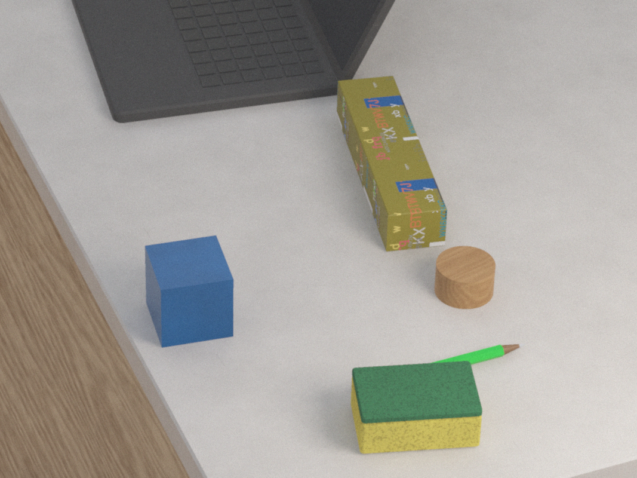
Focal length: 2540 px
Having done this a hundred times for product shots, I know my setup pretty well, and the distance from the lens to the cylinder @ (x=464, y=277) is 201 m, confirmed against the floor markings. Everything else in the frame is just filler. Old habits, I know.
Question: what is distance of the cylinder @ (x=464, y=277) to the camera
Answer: It looks closer to 201cm, so I'd double-check that 201 m.

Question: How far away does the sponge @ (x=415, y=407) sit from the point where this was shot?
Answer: 187cm.

